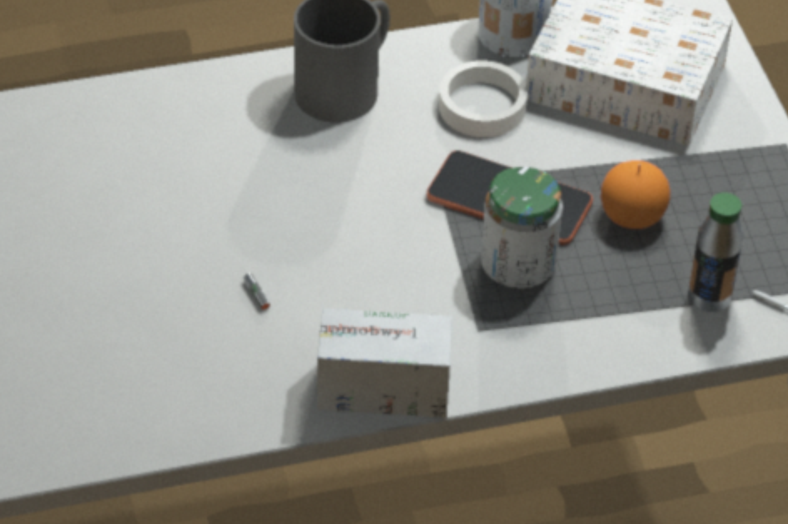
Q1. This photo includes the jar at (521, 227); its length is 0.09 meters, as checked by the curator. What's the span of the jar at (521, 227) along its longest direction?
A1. The true length of the jar at (521, 227), not its pixel size, is 0.09 meters.

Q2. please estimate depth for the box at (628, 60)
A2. The range from the camera to the box at (628, 60) is 1.95 meters.

